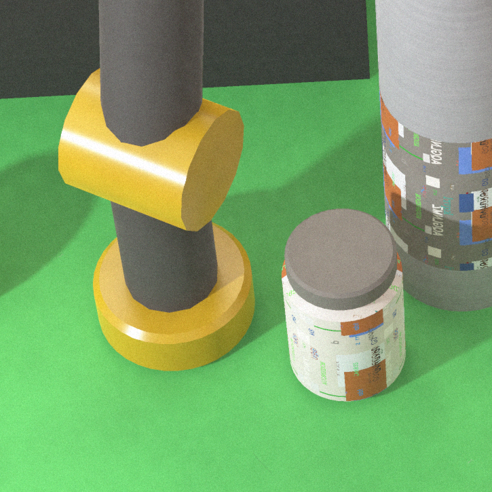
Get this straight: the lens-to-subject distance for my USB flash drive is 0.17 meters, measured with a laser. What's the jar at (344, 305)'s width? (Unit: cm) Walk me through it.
Depth: about 146.0 cm
Opposite edges: (285, 308), (403, 301)
Span in the image = sqrt((403 - 285)^2 + (308 - 301)^2) = 118 px
Focal length: about 2660 px
Physical span = depth * span in the image / focal length = 146.0 * 118 / 2660 = 6.5 cm
